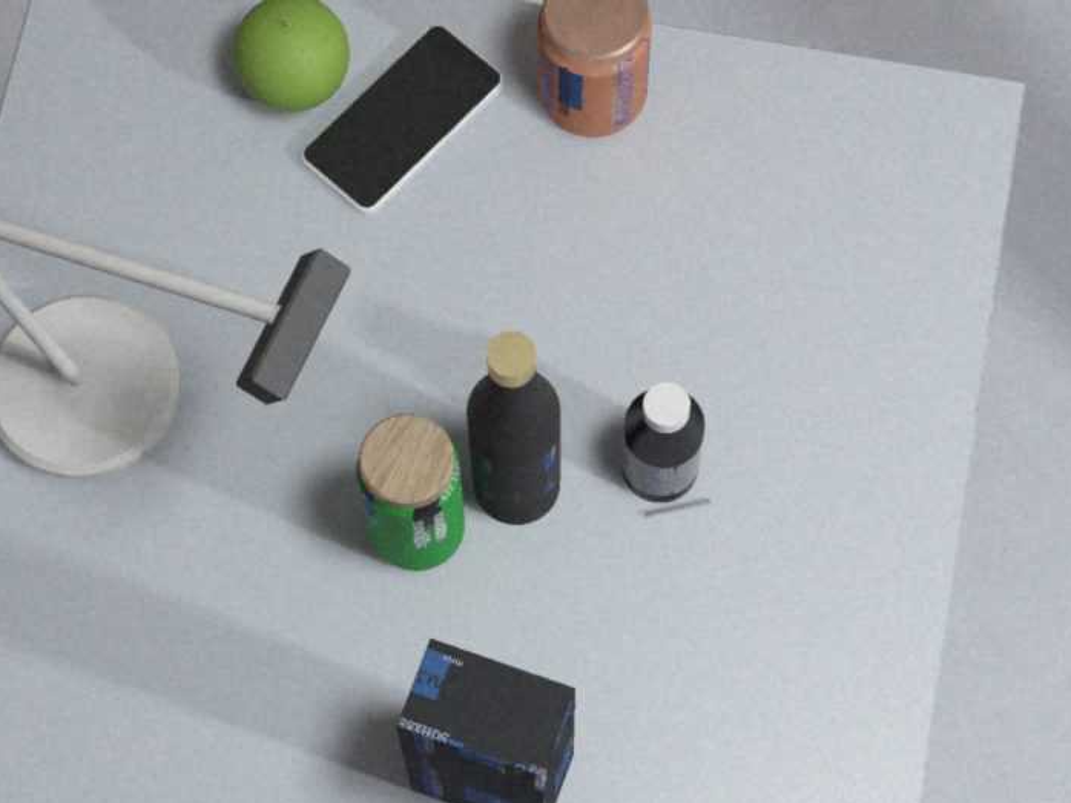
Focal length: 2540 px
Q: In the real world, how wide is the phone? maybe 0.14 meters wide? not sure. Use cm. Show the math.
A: Distance from the camera ≈ 182.0 cm
Edges: (370, 85), (435, 152)
Span in pixels = √((435 - 370)² + (152 - 85)²) = 93 px
Actual span = distance from the camera × span in pixels / focal length = 182.0 × 93 / 2540 = 6.7 cm
